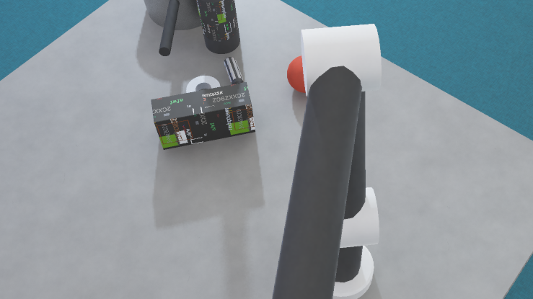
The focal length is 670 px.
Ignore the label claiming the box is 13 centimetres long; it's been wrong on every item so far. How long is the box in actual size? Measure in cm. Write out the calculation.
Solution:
Depth ≈ 123.2 cm
Opposite edges: (155, 125), (251, 107)
Span in the image = √((251 − 155)² + (125 − 107)²) = 98 px
Actual span = depth × span in the image / focal length = 123.2 × 98 / 670 = 18.0 cm
